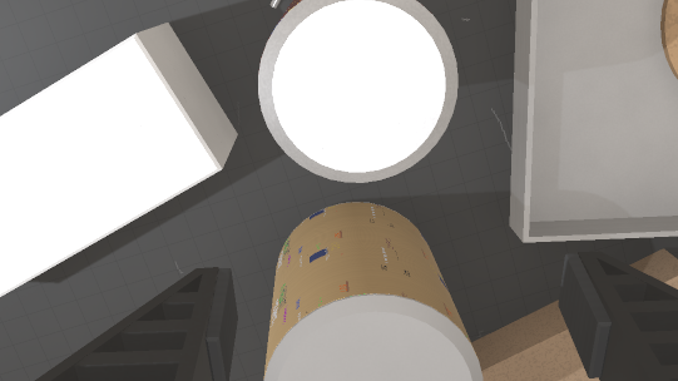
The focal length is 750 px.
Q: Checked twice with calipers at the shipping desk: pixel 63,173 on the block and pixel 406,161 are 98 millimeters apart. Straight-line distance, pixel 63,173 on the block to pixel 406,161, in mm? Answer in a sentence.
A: It's 98 millimeters.
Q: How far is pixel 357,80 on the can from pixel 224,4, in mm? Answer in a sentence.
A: I get 103 millimeters.
